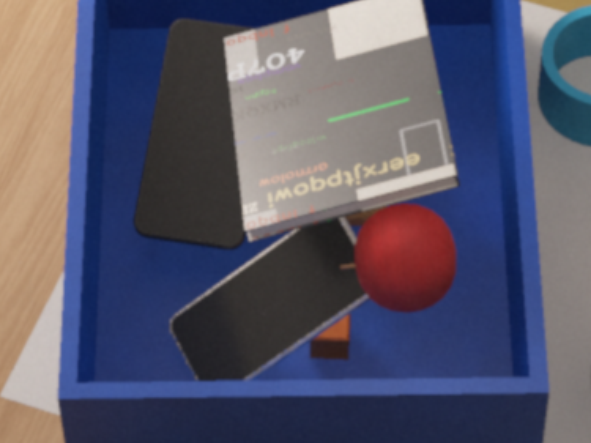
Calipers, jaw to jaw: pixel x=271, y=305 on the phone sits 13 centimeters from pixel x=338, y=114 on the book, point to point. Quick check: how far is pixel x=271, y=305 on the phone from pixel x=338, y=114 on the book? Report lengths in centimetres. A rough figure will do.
13 centimeters
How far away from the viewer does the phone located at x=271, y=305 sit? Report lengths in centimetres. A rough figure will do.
approx. 173 centimeters
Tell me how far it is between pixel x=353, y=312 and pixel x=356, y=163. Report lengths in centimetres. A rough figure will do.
approx. 14 centimeters
